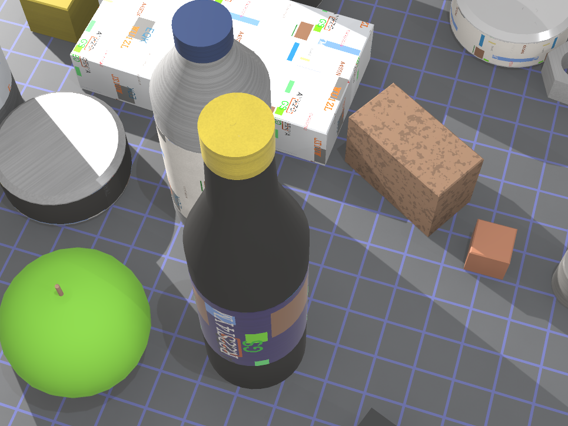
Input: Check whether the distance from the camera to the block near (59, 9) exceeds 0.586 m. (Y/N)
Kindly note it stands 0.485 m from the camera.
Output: N
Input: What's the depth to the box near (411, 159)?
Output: roughly 0.425 m
